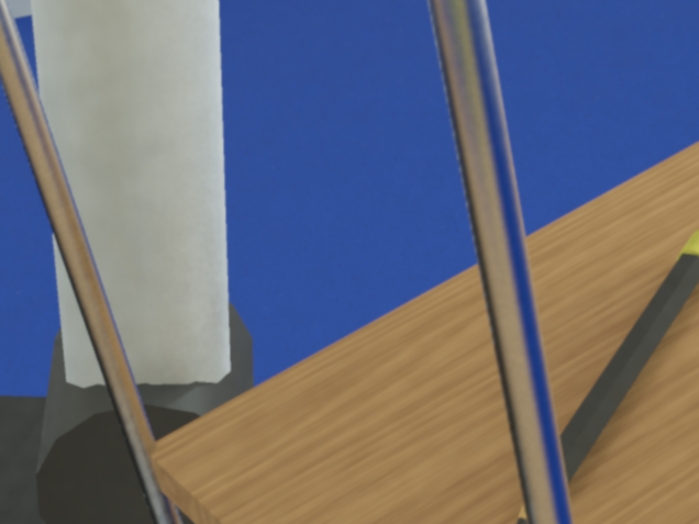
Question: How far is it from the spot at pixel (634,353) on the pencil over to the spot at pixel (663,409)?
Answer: 19mm

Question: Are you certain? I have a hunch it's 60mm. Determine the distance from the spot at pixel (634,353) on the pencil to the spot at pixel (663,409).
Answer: 19mm

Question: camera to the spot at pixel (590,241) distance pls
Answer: 583mm

